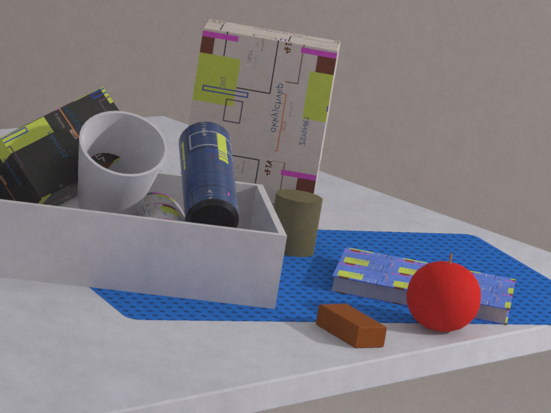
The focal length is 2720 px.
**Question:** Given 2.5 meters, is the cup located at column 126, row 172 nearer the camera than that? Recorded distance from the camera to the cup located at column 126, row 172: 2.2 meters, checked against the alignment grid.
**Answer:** Yes.

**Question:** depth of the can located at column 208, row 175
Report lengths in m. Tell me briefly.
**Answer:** Depth: 2.2 meters.

